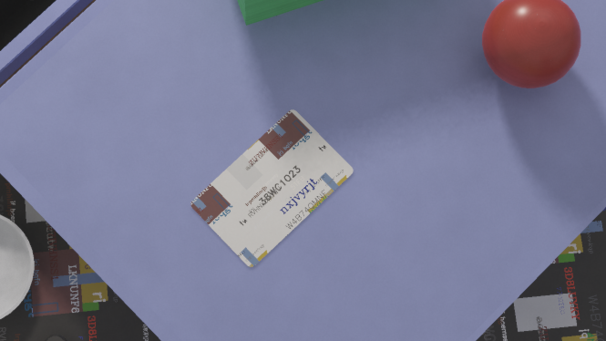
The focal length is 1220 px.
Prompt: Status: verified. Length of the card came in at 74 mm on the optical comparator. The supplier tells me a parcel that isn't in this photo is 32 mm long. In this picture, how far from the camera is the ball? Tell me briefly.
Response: Depth: 595 mm.

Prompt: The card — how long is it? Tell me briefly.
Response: Based on your figure, 74 mm.

